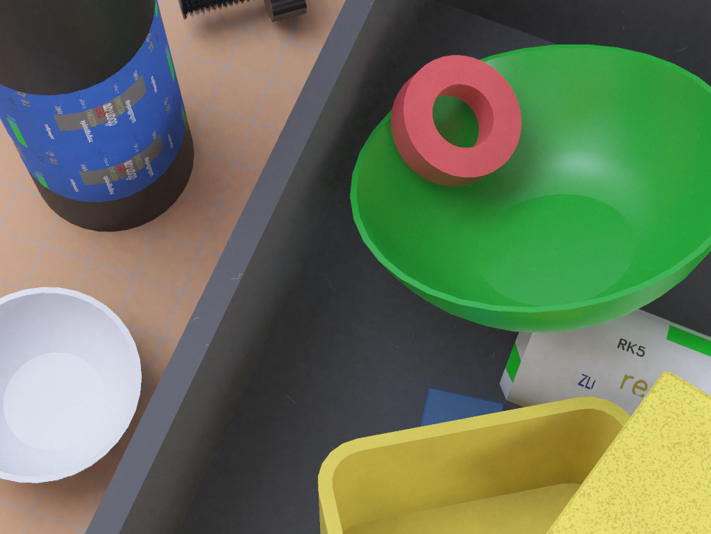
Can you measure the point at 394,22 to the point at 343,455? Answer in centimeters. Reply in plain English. My estimate is 24.2cm.
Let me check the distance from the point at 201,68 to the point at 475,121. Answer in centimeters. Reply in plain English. About 16.6cm, straight-line.
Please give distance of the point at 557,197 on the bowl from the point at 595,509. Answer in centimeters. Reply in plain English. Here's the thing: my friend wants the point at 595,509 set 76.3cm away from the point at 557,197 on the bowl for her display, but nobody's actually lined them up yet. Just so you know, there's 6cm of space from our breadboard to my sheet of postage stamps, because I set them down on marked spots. Straight line: 18cm.
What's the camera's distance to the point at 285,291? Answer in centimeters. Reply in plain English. Close to 72.1cm.
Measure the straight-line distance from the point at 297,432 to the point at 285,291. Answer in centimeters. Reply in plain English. approx 7.2cm
